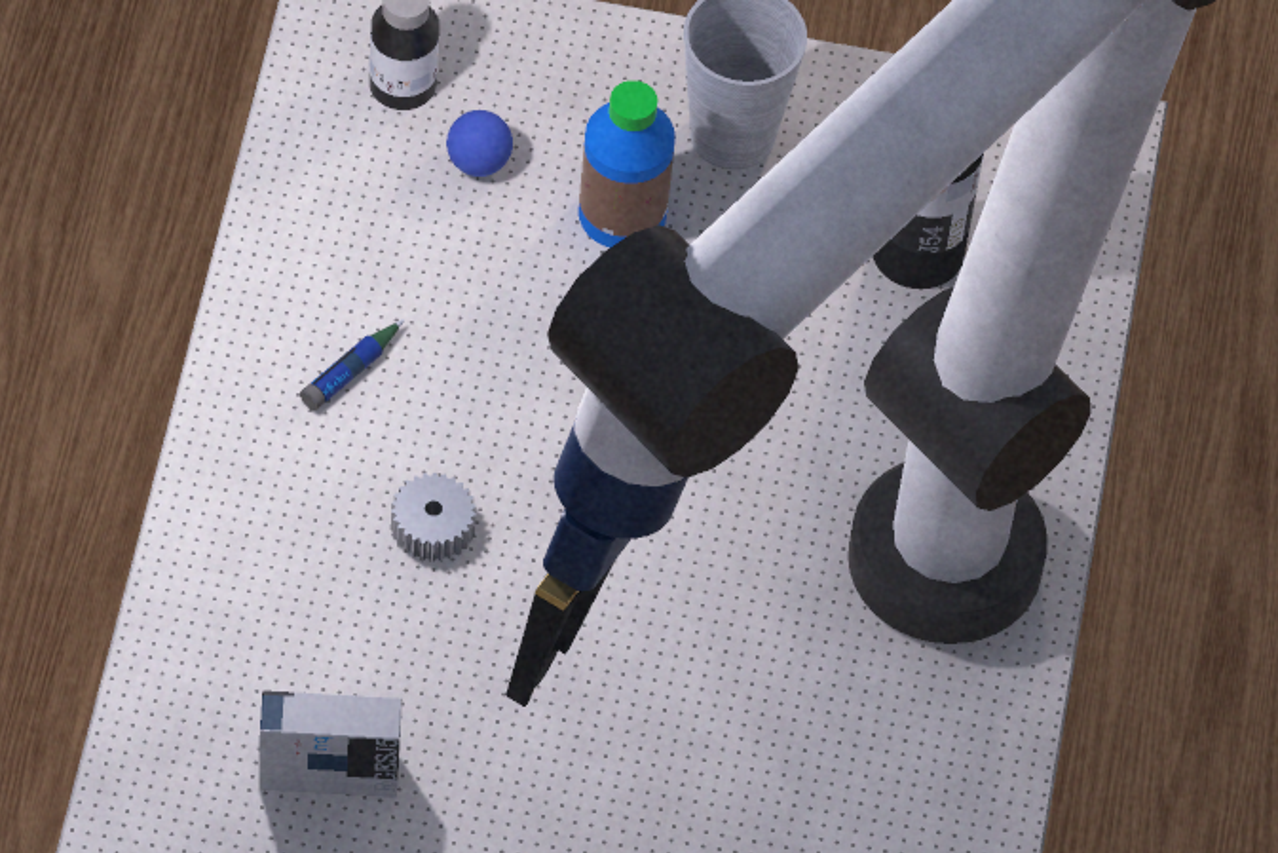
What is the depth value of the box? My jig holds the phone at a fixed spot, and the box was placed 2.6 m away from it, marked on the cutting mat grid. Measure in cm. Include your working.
Distance = 260.0 cm (given)
Answer: 260.0 cm
